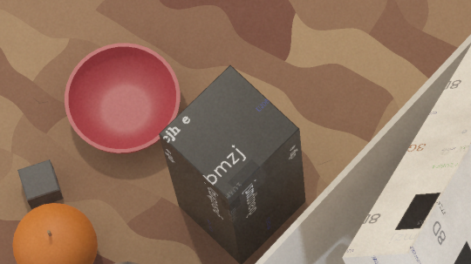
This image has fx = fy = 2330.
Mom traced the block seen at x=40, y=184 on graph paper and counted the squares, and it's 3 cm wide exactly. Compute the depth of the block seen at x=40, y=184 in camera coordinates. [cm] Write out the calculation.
True span = 3.0 cm (given)
Edges: (23, 189), (56, 179)
Span in pixels = sqrt((56 - 23)**2 + (189 - 179)**2) = 34 px
Depth = focal length * true span / span in pixels = 2330 * 3.0 / 34 = 205.6 cm
